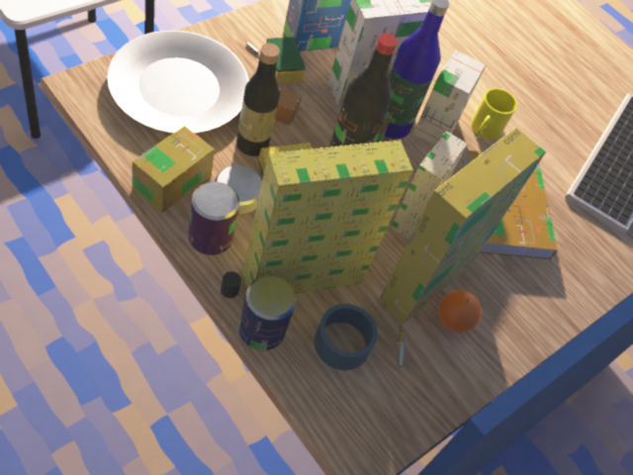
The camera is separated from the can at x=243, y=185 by 1.36 m.
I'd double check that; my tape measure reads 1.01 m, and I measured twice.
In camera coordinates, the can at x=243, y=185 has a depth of 1.01 m.
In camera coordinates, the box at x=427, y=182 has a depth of 0.95 m.
